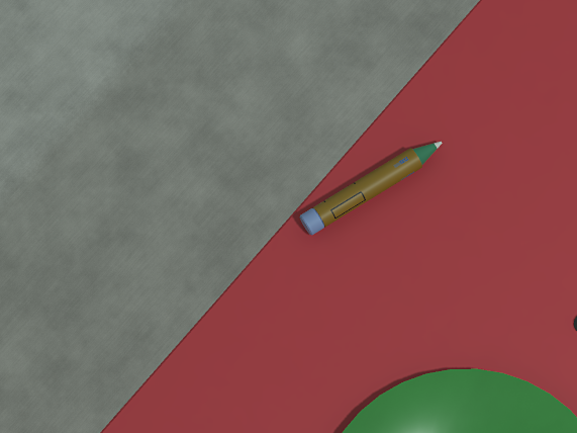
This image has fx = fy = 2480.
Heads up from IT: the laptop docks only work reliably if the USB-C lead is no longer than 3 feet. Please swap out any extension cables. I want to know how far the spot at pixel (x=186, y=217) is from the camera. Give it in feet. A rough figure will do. 9 feet.
